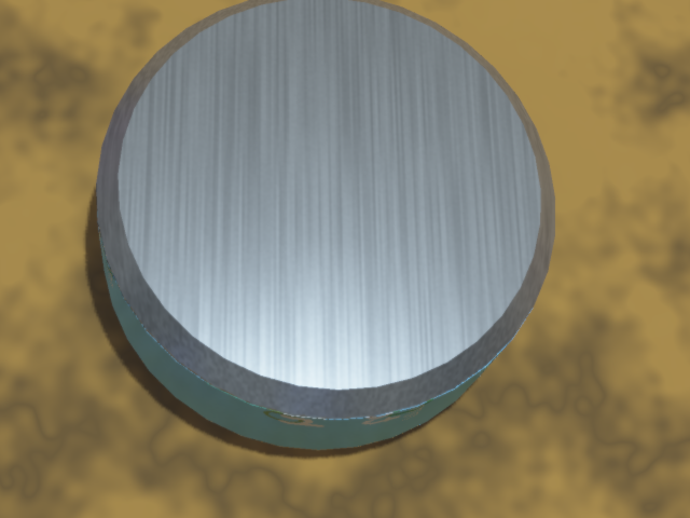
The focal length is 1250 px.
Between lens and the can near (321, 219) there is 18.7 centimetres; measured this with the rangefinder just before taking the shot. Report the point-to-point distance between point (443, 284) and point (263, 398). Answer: 3.2 centimetres
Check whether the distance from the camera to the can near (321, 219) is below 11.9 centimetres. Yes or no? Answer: No
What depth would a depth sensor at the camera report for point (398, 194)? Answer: 19 centimetres
